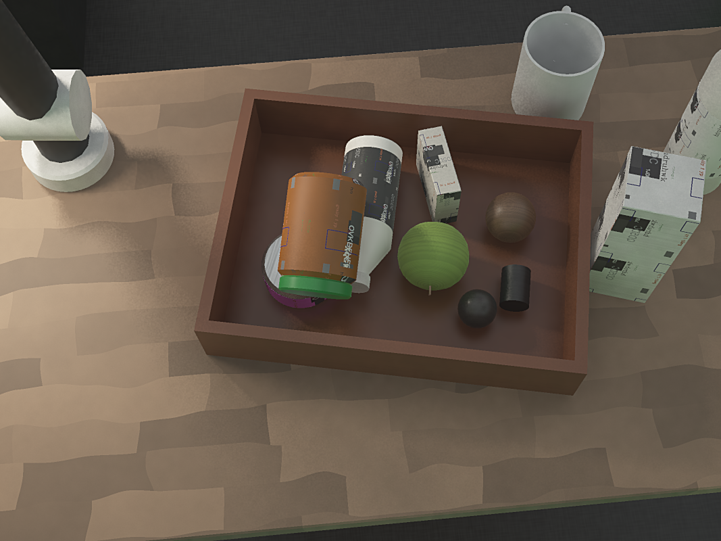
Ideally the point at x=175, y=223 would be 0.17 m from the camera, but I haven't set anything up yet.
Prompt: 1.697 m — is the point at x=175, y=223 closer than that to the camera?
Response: yes

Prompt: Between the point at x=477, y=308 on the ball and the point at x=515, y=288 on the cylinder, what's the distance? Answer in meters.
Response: The direct distance between the point at x=477, y=308 on the ball and the point at x=515, y=288 on the cylinder works out to 0.052 m.

